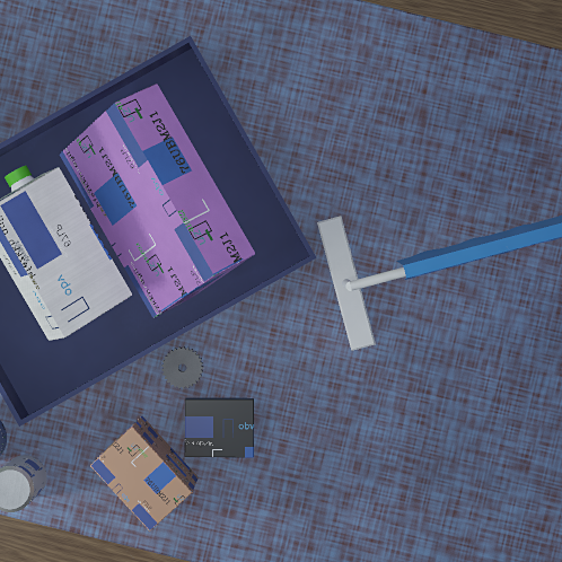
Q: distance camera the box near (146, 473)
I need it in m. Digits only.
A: 2.35
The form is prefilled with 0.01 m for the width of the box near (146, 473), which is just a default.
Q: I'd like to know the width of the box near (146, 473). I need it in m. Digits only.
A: 0.1
